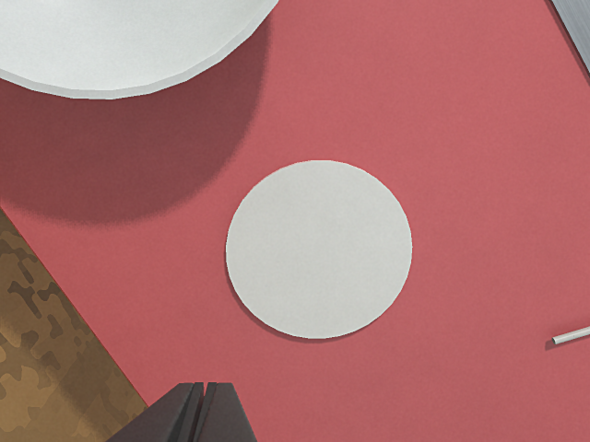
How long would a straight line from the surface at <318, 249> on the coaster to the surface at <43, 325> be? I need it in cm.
30cm
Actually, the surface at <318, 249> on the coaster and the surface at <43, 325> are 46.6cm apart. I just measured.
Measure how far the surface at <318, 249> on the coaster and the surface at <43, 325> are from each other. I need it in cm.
46.6cm
